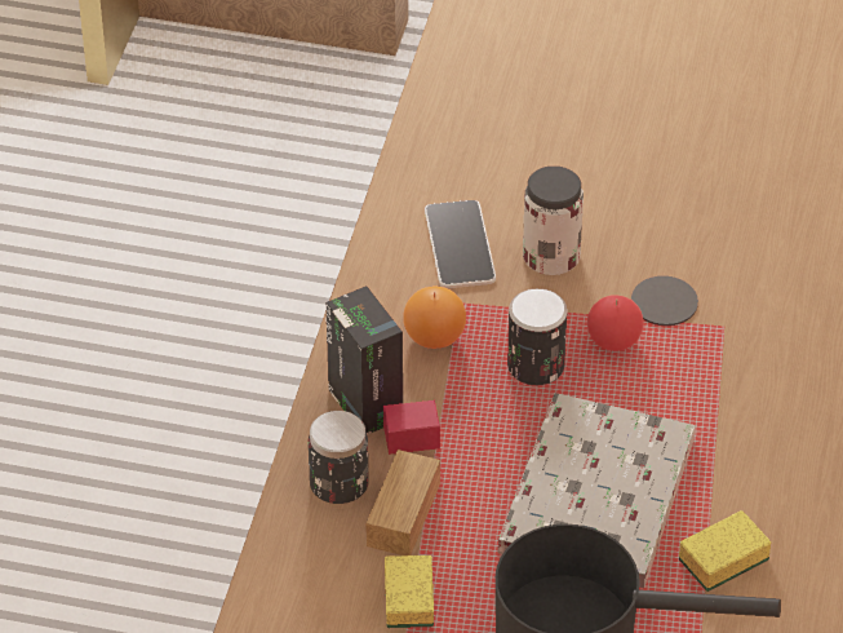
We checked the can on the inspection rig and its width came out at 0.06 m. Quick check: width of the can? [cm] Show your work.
Physical size ≈ 6.0 cm (given)
So the width is 6.0 cm.
